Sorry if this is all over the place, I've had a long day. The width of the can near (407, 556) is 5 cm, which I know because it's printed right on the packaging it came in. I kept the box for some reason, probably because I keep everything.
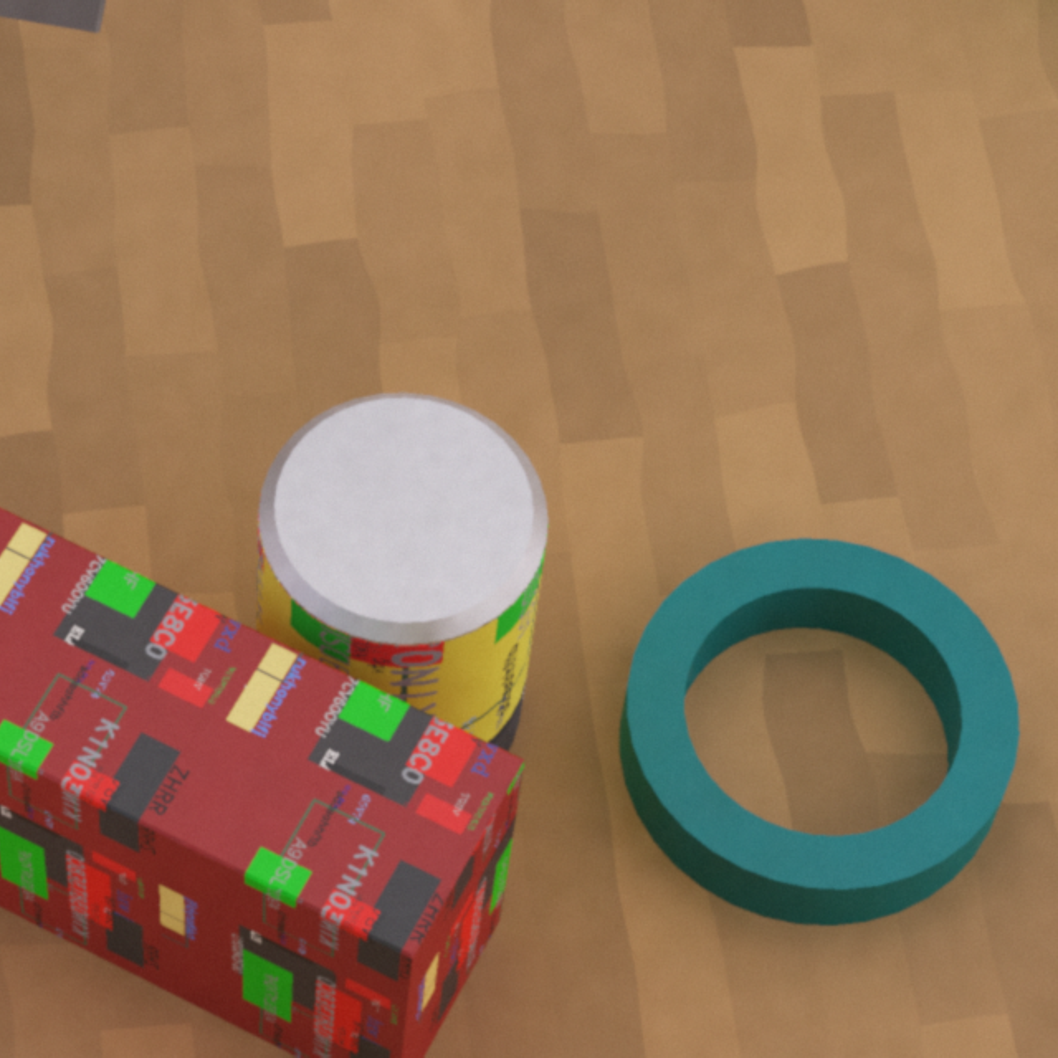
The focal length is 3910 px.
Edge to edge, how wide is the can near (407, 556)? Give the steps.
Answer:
Real size ≈ 5.0 cm (as stated)
No estimate is needed, so the answer is 5.0 cm.
